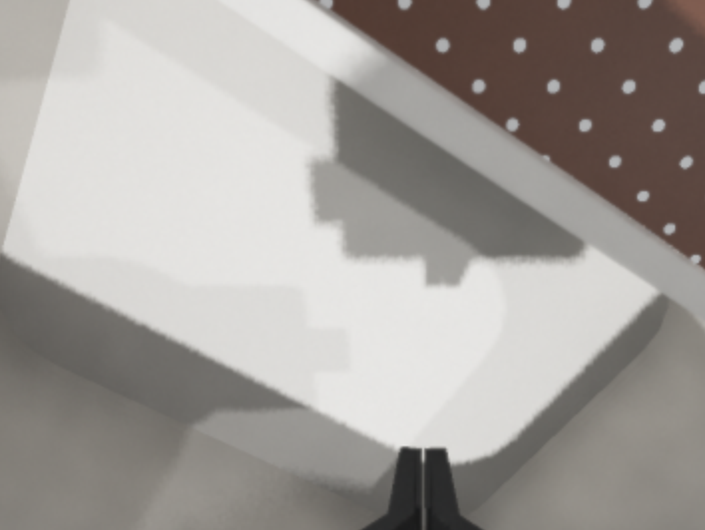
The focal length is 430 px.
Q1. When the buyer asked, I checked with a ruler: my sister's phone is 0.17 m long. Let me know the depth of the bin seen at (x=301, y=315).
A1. 0.17 m

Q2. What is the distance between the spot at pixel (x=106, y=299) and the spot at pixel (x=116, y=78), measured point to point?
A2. 0.083 m

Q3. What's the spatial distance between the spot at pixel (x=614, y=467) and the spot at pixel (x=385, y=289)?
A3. 0.101 m

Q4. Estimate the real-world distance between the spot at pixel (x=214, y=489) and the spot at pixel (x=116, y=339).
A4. 0.072 m

